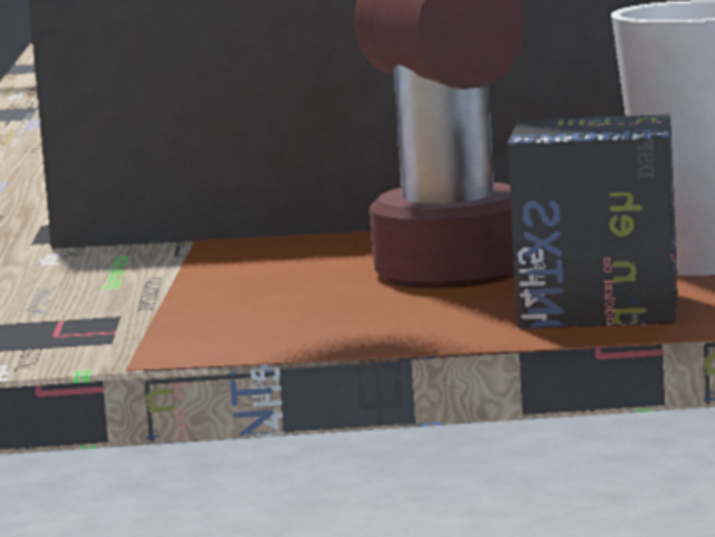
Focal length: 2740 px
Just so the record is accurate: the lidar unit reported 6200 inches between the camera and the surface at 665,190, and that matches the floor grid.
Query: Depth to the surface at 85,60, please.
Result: around 50.7 inches
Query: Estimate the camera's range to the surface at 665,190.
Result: That 6200 inches doesn't fit this picture. I'd estimate 42 inches.
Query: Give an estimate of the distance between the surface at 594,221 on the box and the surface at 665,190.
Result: around 1.2 inches
